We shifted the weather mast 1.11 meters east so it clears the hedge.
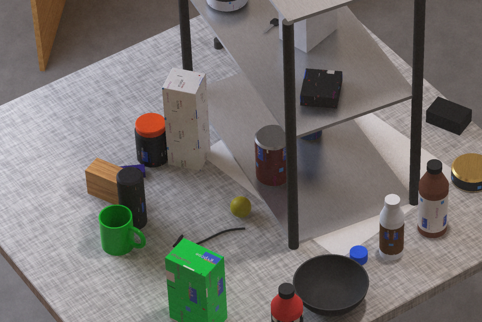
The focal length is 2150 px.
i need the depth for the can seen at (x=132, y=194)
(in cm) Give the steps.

Actual size ≈ 5.1 cm
Endpoints: (118, 199), (144, 197)
Apparent size = sqrt((144 - 118)^2 + (199 - 197)^2) = 26 px
Distance from the camera = focal length * actual size / apparent size = 2150 * 5.1 / 26 = 421.7 cm
